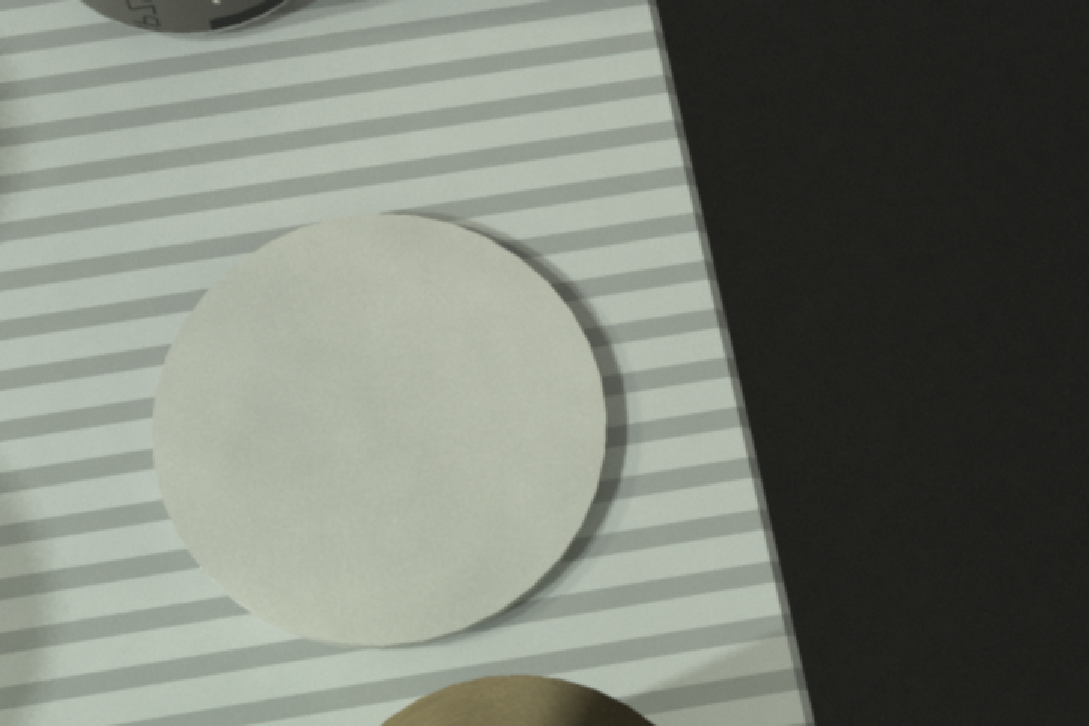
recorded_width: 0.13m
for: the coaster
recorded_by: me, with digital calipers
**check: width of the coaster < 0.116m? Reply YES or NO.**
NO

